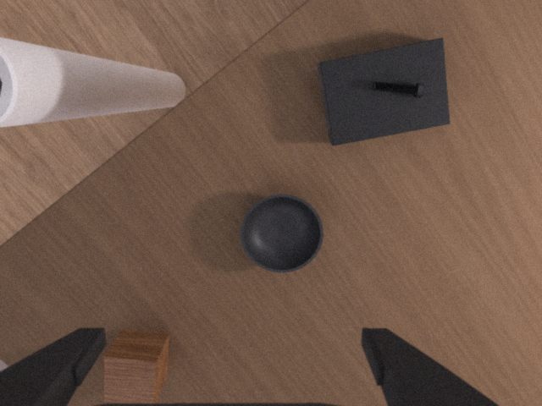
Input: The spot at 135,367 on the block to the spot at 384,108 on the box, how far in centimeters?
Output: About 35.5 cm.
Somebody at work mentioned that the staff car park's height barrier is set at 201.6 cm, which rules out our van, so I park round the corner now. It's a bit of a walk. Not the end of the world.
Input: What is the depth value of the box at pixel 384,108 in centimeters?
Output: 38 cm from the camera.
